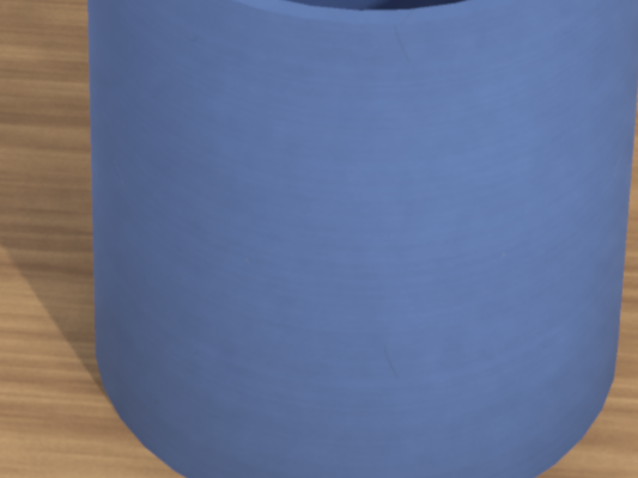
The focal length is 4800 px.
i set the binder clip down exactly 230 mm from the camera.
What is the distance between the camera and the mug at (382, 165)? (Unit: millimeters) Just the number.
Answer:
720
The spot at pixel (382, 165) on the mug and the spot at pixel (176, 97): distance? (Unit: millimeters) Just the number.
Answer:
33
